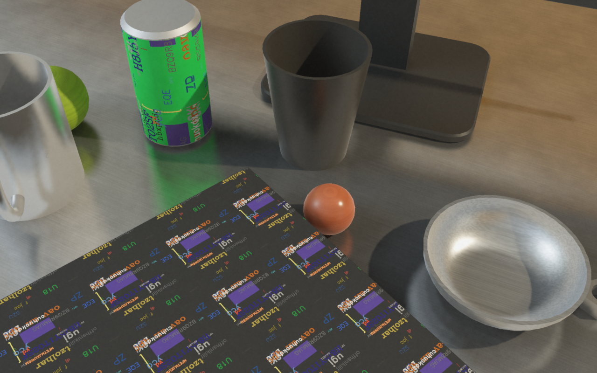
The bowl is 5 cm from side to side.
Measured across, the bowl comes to 5 cm.
